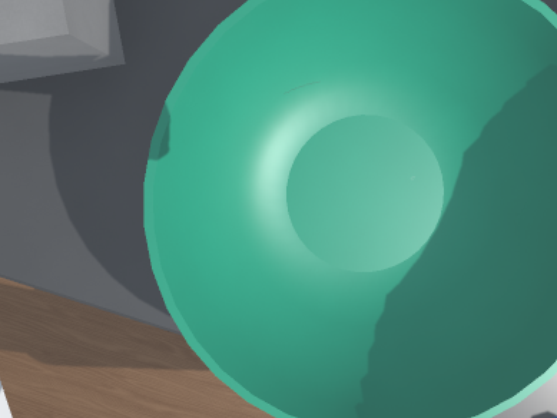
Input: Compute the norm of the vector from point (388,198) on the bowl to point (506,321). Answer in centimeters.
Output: 6
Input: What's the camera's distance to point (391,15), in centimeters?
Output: 19
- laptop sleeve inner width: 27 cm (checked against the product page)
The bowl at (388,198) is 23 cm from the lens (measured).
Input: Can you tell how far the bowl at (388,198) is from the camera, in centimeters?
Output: 23
